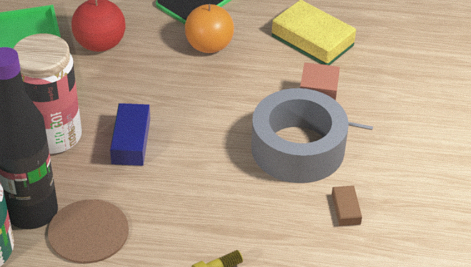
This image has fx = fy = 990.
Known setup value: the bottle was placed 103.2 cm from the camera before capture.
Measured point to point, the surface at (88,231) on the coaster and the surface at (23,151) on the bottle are 13.5 cm apart.
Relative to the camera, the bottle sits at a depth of 103.2 cm.
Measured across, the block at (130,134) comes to 4.1 cm.
